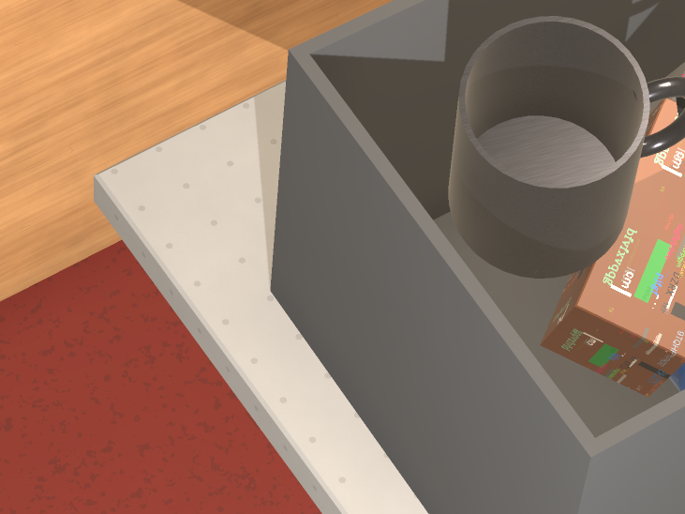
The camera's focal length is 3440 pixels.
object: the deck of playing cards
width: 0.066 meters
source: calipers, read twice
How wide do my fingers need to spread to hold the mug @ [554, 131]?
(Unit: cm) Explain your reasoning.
Depth ≈ 165.2 cm
Endpoints: (458, 98), (631, 193)
Size in the image = √((631 - 458)² + (193 - 98)²) = 197 px
True size = depth · size in the image / focal length = 165.2 · 197 / 3440 = 9.5 cm
